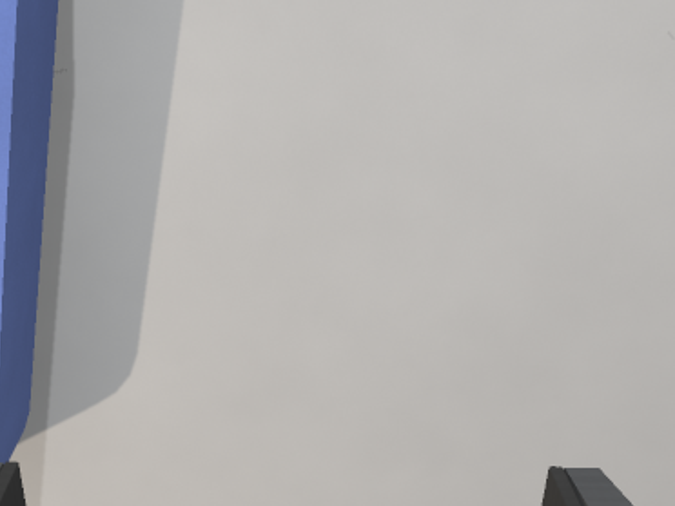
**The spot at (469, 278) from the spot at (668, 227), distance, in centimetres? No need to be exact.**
6 cm

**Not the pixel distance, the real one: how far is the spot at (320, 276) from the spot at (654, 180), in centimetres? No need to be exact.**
10 cm

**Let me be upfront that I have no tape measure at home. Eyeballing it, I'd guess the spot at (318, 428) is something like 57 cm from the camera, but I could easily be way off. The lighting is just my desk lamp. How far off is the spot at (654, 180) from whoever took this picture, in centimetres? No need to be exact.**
23 cm

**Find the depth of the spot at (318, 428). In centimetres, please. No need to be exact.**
26 cm

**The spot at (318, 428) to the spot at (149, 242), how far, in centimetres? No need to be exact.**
9 cm

